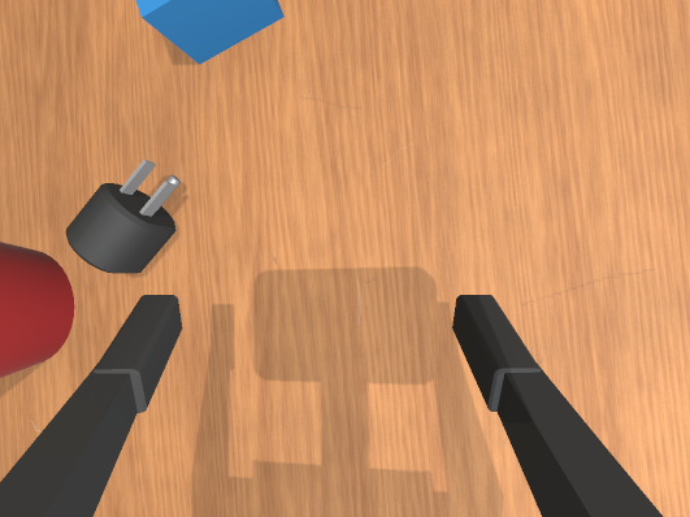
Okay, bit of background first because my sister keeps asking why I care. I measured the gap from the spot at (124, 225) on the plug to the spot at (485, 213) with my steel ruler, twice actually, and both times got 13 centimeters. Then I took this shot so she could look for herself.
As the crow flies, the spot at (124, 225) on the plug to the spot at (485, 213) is 13 centimeters.
